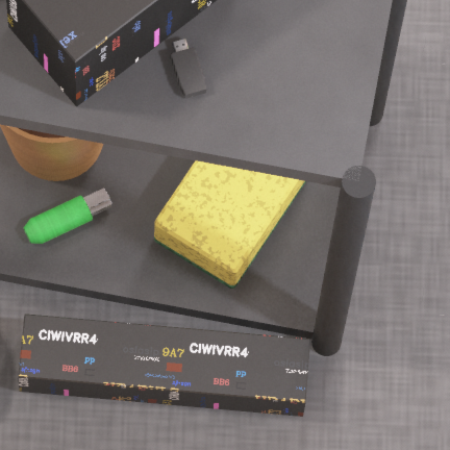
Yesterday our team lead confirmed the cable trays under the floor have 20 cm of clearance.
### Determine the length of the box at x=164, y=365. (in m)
0.18 meters.

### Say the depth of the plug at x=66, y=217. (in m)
2.34 meters.

